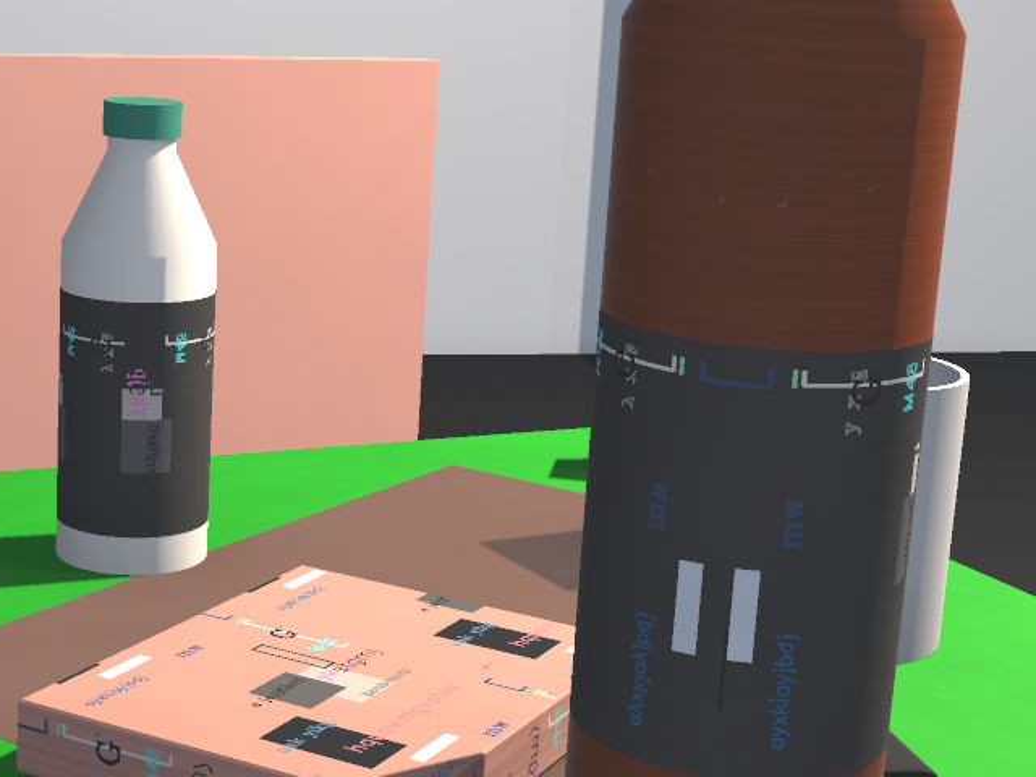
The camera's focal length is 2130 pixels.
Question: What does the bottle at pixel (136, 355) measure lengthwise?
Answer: Approx. 18.2 cm

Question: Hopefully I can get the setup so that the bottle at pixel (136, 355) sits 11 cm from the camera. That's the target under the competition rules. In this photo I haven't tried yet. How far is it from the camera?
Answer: Approx. 80.2 cm

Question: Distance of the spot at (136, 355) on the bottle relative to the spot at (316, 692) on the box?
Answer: Approx. 19.9 cm

